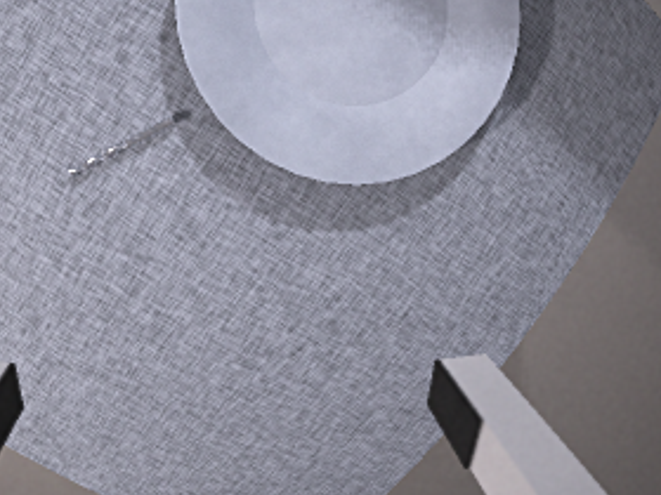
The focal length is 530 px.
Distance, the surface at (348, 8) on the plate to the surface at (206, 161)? 150 millimeters
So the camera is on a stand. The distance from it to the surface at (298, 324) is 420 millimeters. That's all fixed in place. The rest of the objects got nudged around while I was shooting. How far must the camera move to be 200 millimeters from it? 220 millimeters
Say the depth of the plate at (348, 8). 343 millimeters
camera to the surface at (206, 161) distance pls 362 millimeters
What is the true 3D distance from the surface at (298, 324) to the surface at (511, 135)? 225 millimeters
